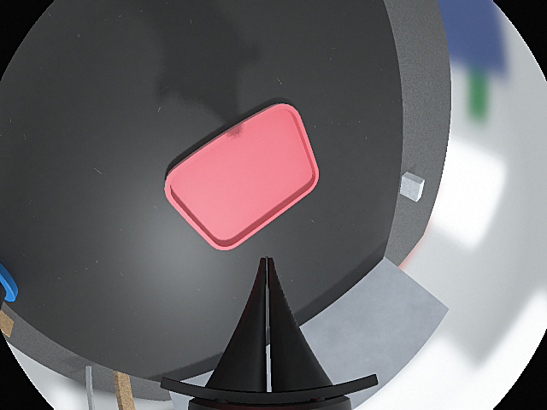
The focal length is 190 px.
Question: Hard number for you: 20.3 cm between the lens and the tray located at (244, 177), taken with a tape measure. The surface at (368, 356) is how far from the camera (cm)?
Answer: 36.9 cm.

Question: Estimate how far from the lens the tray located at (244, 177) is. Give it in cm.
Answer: 20.3 cm.

